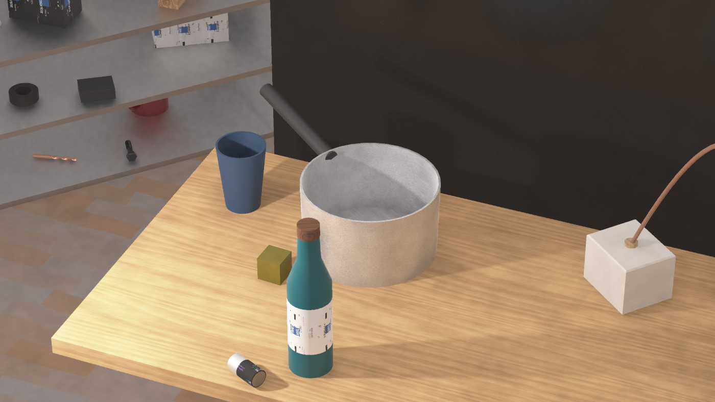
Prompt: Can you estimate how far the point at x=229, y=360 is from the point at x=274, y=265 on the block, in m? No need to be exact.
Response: Approximately 0.2m.

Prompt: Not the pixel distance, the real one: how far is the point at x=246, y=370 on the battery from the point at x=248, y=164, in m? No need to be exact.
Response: It's about 0.4m.

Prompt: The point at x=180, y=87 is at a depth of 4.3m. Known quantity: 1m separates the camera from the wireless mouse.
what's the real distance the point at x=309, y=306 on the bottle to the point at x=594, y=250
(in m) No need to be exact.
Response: It comes to 0.4m.

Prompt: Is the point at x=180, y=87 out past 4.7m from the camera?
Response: no

